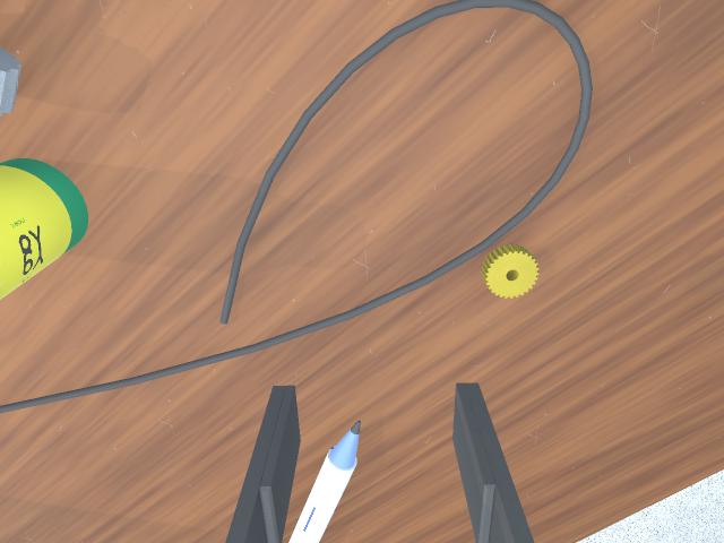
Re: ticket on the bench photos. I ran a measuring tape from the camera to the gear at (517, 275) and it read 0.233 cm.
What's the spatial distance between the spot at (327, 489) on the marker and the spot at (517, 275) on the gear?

About 0.172 m

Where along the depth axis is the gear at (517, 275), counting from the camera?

Roughly 0.233 m. The 0.233 cm figure must have the wrong number or unit.

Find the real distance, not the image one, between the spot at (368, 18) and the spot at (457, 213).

About 0.094 m

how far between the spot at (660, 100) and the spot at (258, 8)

About 0.176 m

